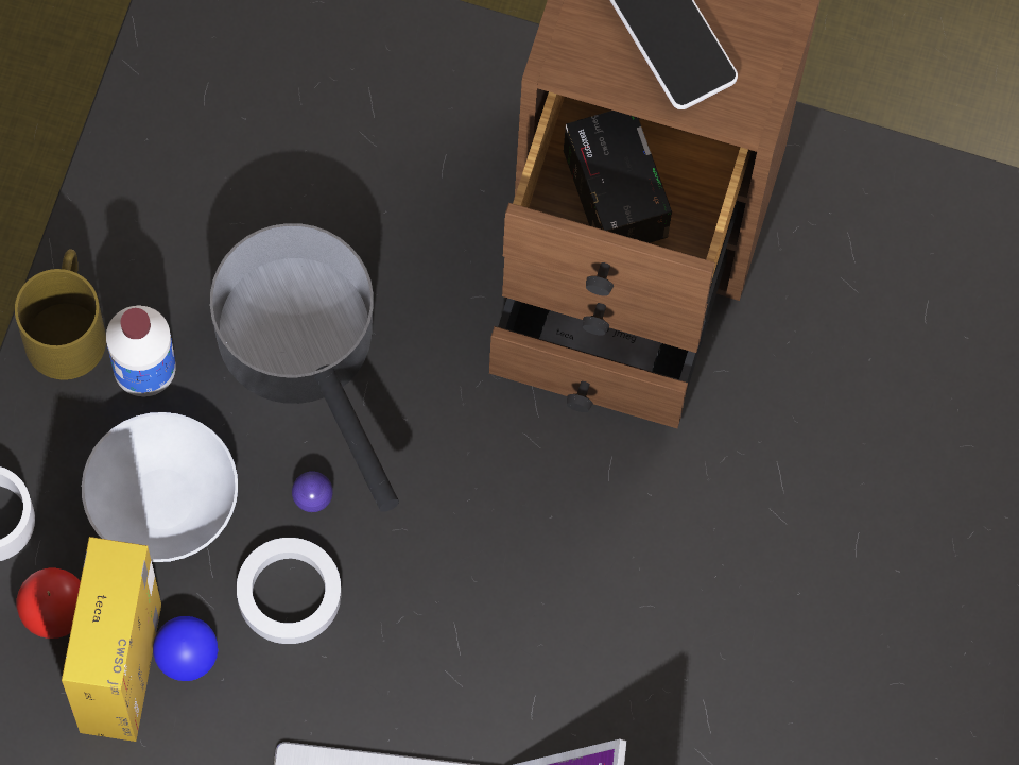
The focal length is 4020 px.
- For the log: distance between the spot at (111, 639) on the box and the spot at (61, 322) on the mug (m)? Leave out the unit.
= 0.47
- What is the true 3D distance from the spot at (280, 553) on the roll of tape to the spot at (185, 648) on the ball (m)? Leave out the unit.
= 0.15
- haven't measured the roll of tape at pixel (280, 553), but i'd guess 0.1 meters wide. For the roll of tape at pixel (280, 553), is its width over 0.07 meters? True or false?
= True.
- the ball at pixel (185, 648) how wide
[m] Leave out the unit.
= 0.06
